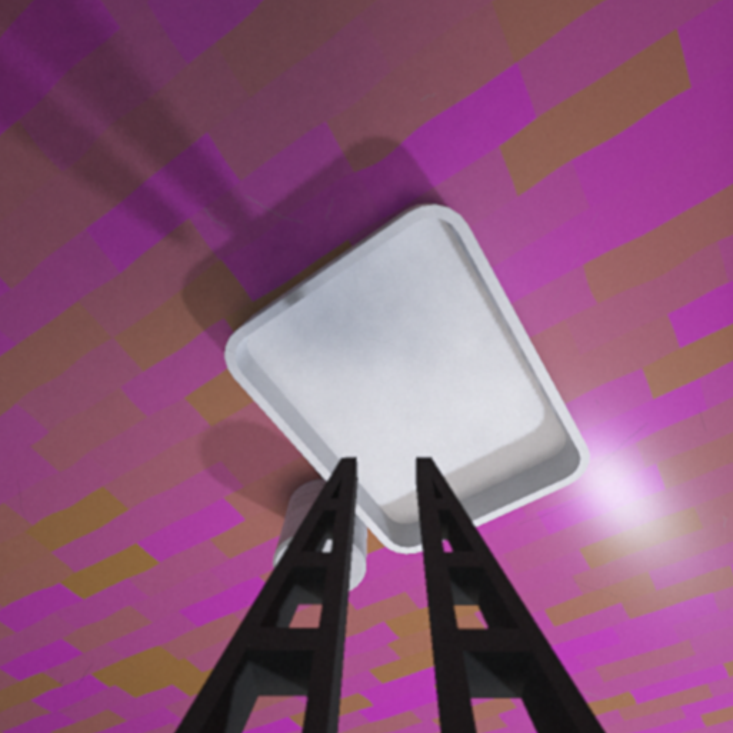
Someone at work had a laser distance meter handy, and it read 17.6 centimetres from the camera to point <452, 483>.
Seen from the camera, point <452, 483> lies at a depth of 17.6 centimetres.
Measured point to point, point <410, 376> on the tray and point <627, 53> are 12.3 centimetres apart.
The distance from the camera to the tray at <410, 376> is 15.4 centimetres.
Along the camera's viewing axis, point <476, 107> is 11.6 centimetres out.
